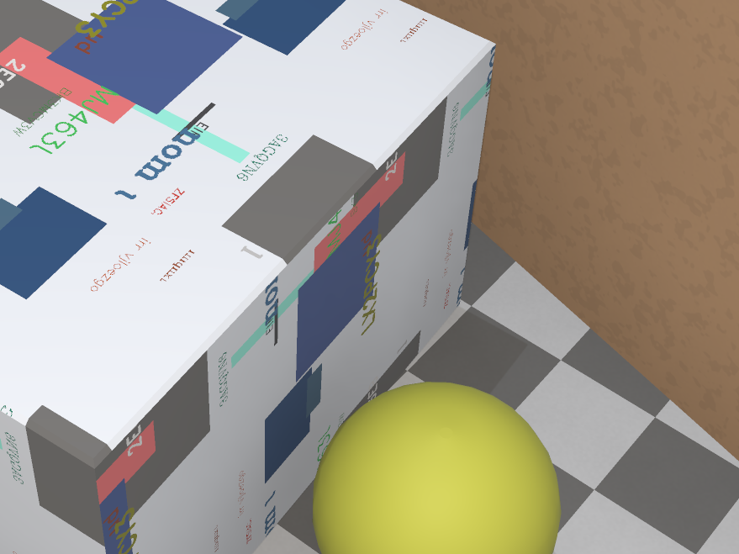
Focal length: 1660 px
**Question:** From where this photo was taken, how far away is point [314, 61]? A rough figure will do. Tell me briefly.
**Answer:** The z-distance from the camera to point [314, 61] is 10 in.

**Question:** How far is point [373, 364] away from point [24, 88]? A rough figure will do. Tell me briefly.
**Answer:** Point [373, 364] and point [24, 88] are 3 in apart.

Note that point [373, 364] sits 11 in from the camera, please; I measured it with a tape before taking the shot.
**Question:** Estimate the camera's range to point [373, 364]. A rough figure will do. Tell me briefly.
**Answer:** The depth at point [373, 364] is 11 in.

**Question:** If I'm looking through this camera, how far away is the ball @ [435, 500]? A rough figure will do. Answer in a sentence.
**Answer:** The range from the camera to the ball @ [435, 500] is 9 in.

